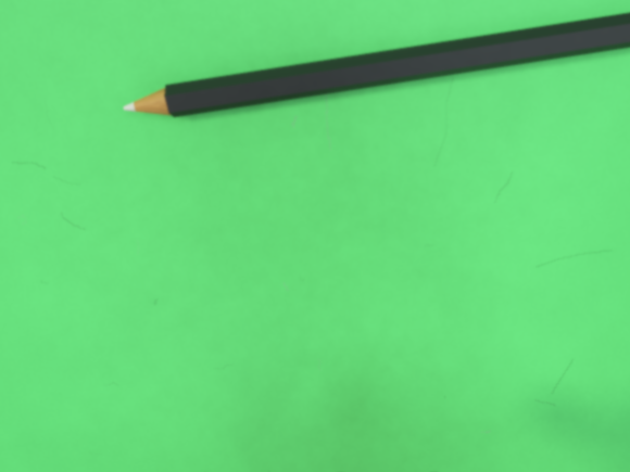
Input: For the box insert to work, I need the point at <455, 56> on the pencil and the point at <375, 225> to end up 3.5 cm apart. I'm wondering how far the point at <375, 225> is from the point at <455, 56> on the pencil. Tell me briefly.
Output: Somewhere around 4.8 cm.
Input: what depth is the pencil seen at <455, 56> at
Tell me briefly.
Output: 15.8 cm, roughly.
